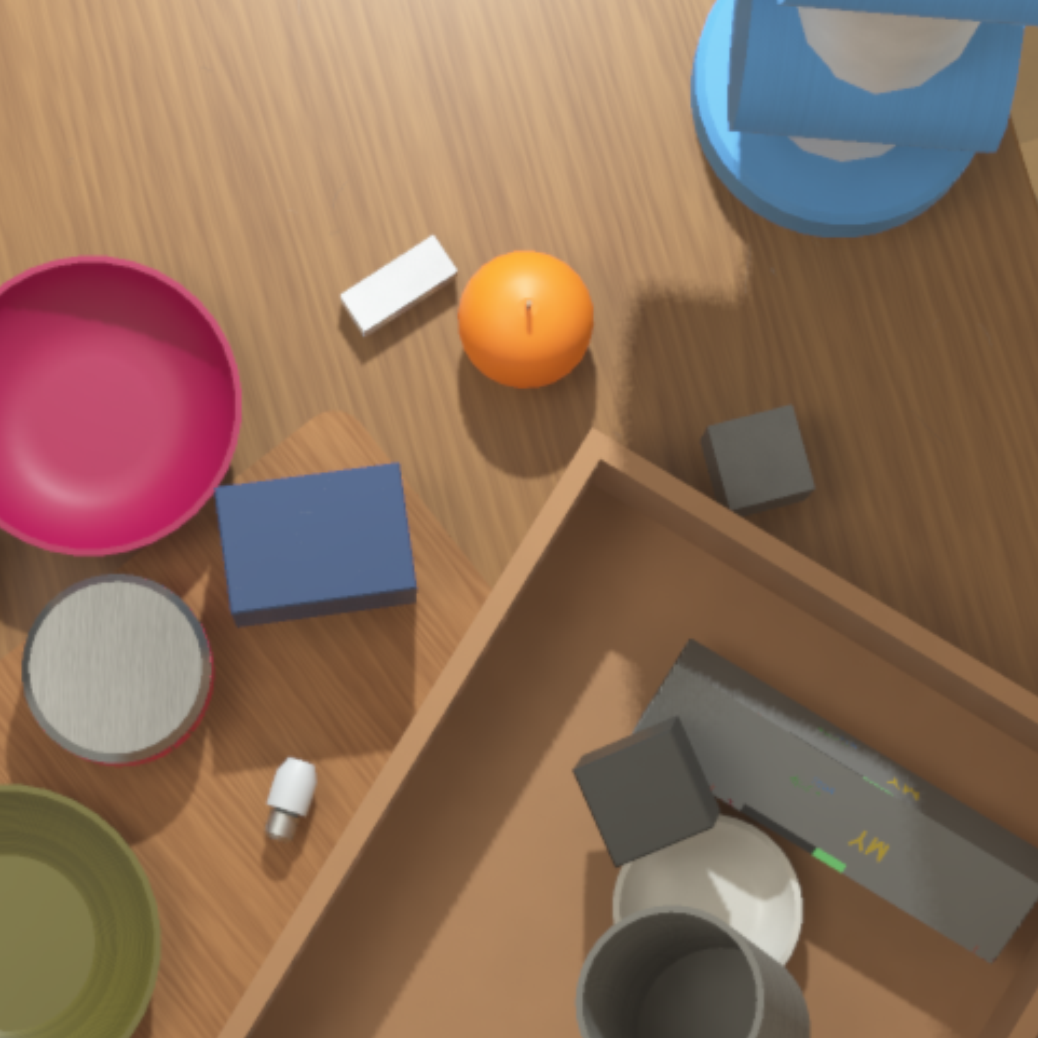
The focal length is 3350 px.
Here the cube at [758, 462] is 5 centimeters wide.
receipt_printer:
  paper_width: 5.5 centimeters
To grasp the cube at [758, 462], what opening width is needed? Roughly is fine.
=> 5 centimeters
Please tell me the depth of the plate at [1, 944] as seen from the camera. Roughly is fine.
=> 178 centimeters
